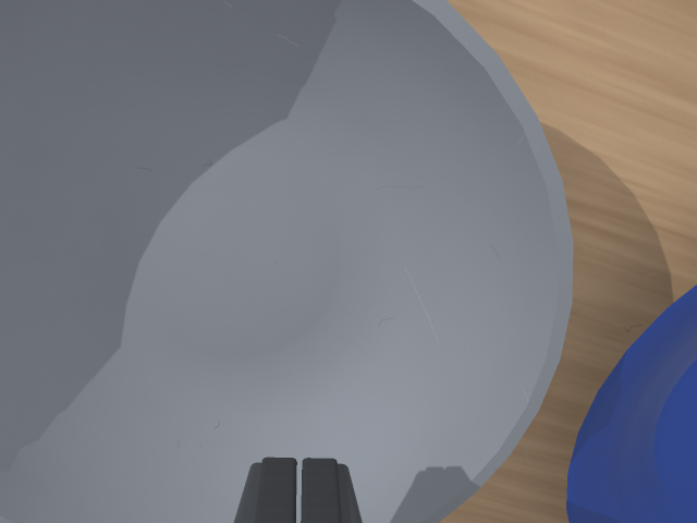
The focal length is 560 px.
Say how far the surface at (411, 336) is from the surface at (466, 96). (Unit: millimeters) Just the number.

65

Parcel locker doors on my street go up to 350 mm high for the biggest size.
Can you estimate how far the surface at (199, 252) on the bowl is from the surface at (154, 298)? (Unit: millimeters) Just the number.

19

